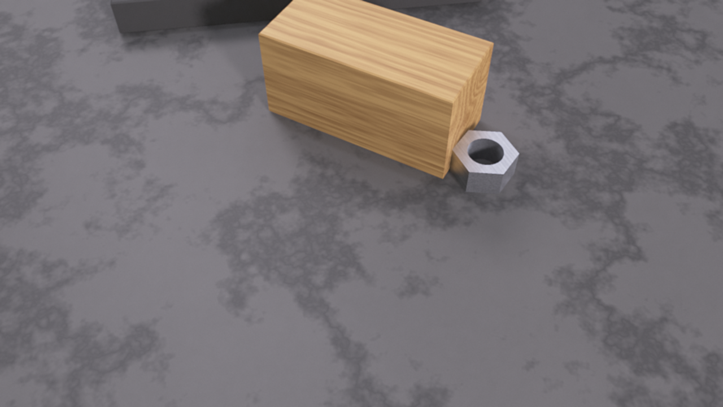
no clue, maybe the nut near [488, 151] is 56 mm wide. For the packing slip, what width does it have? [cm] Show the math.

Distance: about 30.8 cm
Edges: (450, 159), (516, 164)
Span in pixels = sqrt((516 - 450)^2 + (164 - 159)^2) = 66 px
Focal length: about 700 px
Physical span = distance * span in pixels / focal length = 30.8 * 66 / 700 = 2.9 cm
